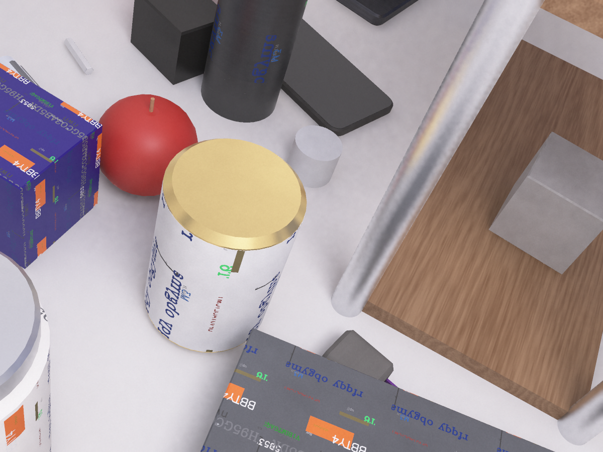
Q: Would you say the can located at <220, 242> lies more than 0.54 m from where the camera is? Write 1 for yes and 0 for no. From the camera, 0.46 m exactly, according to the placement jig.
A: 0
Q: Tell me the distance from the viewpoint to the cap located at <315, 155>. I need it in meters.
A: roughly 0.68 m
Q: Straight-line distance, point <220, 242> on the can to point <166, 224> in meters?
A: roughly 0.04 m
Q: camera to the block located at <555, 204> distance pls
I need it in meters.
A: roughly 0.65 m
